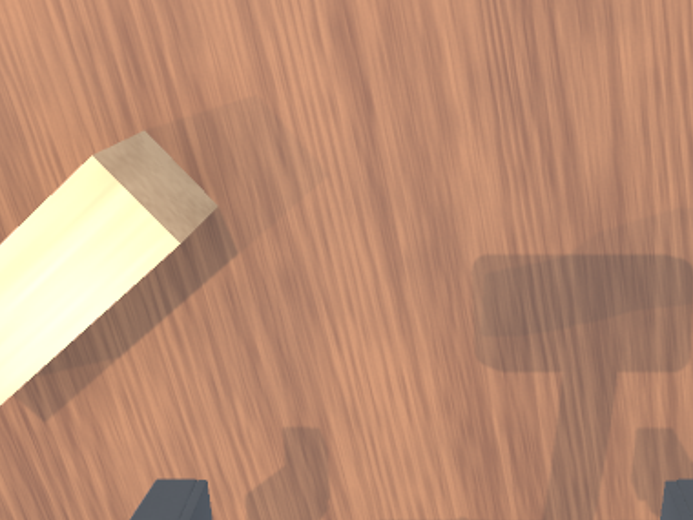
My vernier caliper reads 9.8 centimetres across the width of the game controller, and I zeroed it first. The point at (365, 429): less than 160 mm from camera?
nope
